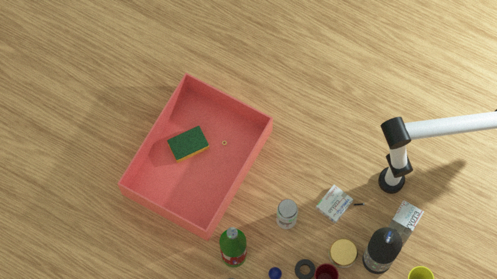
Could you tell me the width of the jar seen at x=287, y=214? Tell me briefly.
Close to 6 centimeters.
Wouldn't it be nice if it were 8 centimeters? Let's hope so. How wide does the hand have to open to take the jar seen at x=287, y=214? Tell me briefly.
I'd put it at 6 centimeters.
